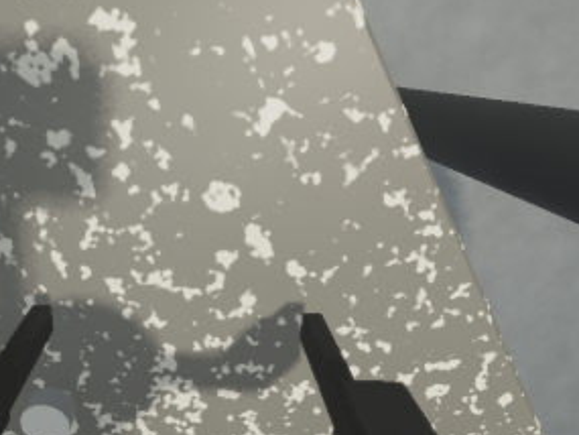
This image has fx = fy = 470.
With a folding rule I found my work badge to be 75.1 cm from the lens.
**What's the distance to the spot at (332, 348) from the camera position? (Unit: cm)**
16.4

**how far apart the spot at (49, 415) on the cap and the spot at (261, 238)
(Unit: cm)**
12.2

